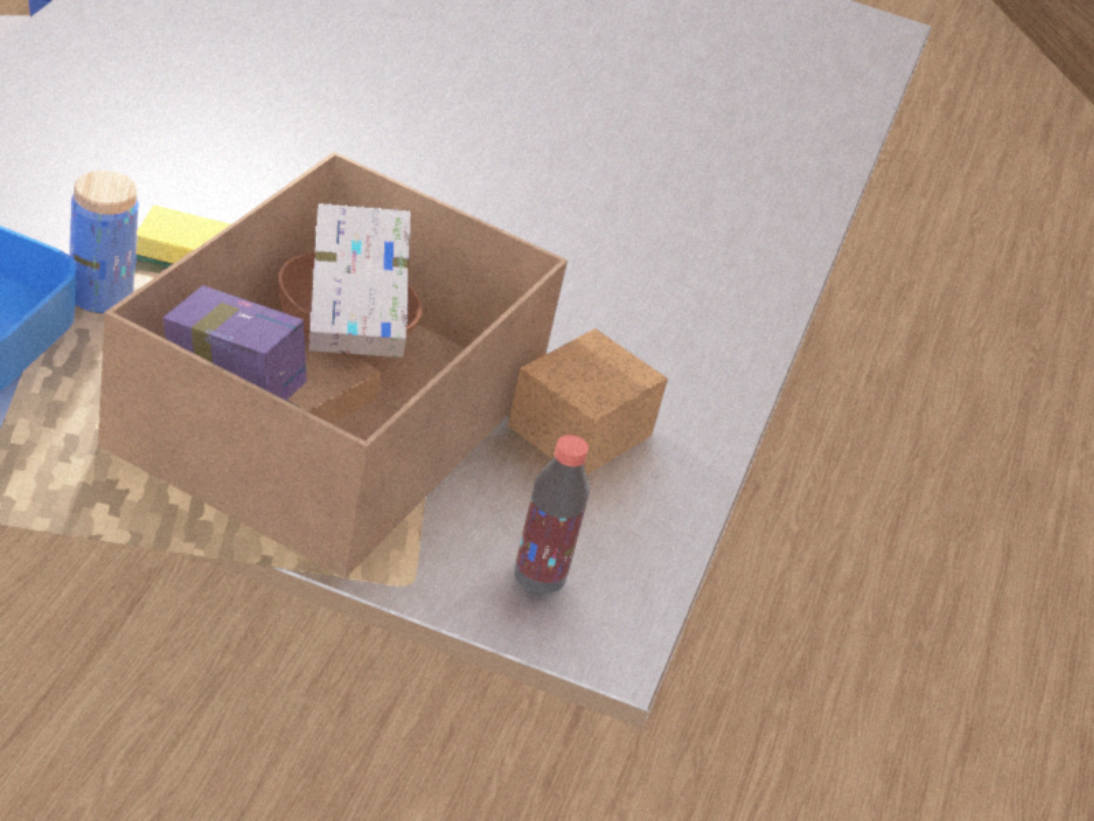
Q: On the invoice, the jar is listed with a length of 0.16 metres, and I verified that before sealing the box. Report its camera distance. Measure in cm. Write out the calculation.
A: Physical size = 16.0 cm (given)
Endpoints: (100, 312), (106, 170)
Size in the image = sqrt((106 - 100)^2 + (312 - 170)^2) = 142 px
Focal length: about 1940 px
Depth = focal length * physical size / size in the image = 1940 * 16.0 / 142 = 218.6 cm
